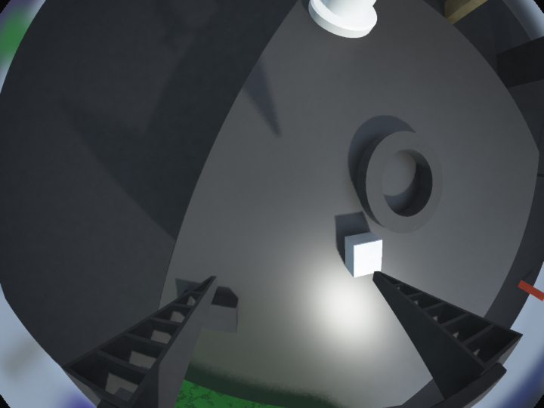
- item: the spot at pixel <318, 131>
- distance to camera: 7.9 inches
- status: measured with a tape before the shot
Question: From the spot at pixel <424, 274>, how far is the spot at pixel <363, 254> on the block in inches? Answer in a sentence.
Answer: I get 5.6 inches.

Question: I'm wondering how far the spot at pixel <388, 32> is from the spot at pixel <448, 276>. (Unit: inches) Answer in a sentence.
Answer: I get 14.6 inches.

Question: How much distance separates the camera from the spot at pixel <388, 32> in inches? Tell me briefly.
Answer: 6.9 inches.

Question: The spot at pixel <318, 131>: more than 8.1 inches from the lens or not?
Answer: nope

